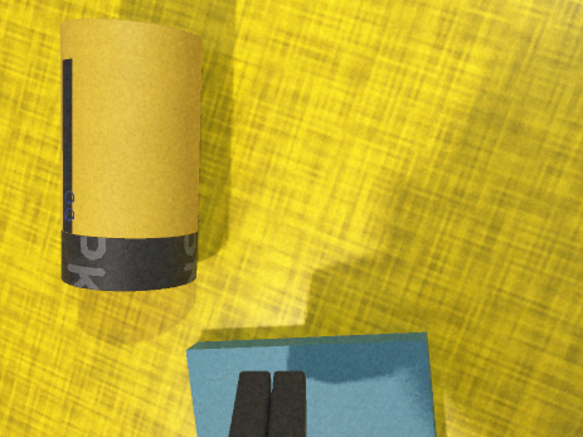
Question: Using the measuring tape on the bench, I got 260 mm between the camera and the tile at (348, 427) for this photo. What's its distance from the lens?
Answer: 260 mm

